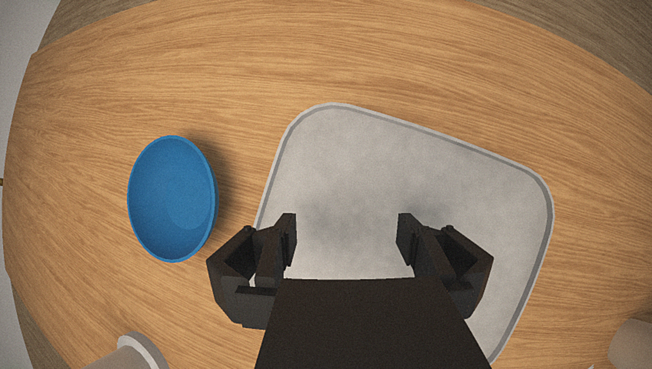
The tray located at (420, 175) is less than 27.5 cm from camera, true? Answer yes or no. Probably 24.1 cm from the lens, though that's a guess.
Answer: yes
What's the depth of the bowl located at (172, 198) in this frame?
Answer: I'd say 23.7 cm.
